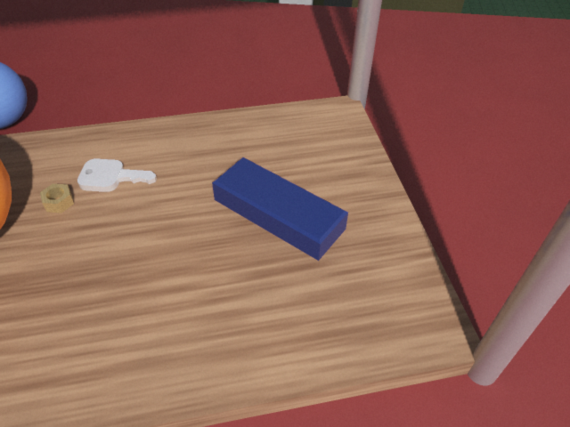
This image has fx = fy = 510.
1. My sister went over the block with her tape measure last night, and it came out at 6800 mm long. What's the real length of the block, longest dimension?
It looks closer to 62 mm, so I'd double-check that 6800 mm.
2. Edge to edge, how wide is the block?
25 mm.
